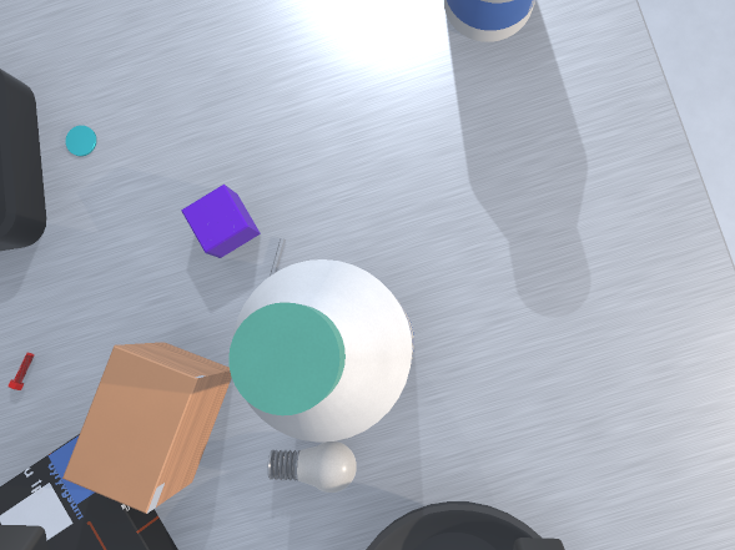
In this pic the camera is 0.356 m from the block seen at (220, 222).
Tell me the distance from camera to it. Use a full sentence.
The camera is separated from the block seen at (220, 222) by 0.356 m.
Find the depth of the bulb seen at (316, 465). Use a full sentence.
The z-distance from the camera to the bulb seen at (316, 465) is 0.343 m.
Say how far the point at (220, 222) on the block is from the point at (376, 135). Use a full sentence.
The Euclidean distance from the point at (220, 222) on the block to the point at (376, 135) measures 0.109 m.
